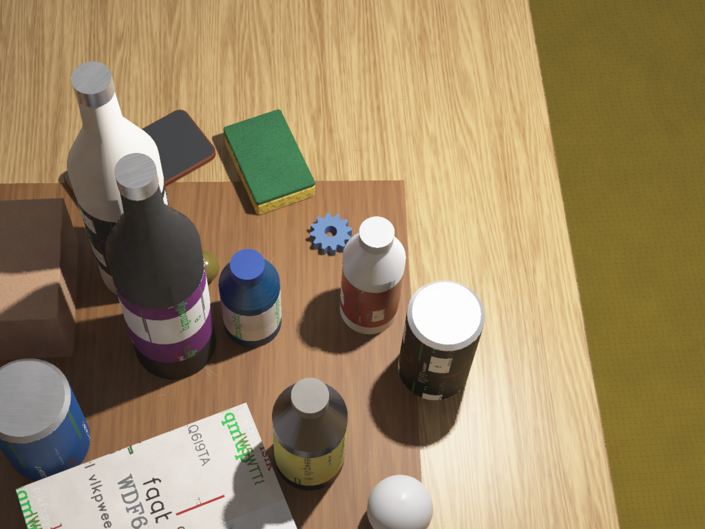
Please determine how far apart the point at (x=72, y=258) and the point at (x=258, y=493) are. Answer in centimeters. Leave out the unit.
29.2
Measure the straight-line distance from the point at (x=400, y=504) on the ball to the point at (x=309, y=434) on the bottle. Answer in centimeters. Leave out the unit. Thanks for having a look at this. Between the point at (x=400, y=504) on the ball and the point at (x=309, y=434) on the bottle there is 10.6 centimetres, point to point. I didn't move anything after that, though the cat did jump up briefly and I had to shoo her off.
10.6
